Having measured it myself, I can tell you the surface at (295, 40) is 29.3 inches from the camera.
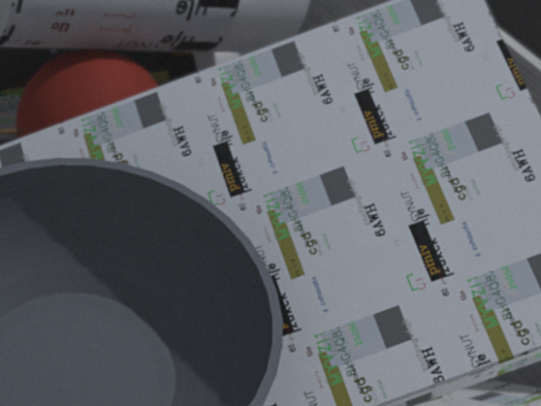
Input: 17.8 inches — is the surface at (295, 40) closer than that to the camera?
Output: no
